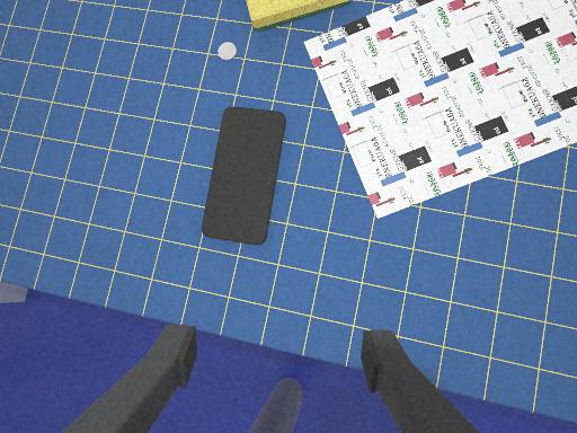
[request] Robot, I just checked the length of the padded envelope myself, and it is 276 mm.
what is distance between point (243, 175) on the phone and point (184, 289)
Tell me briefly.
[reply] roughly 134 mm
